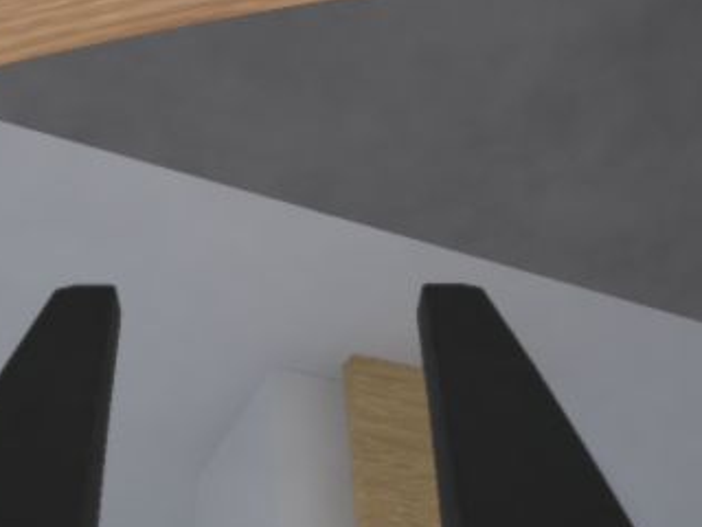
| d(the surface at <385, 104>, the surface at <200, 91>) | 8.5cm |
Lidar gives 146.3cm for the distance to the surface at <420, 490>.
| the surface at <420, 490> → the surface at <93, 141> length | 121.8cm |
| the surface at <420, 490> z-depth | 146.3cm |
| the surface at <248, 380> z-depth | 165.8cm |
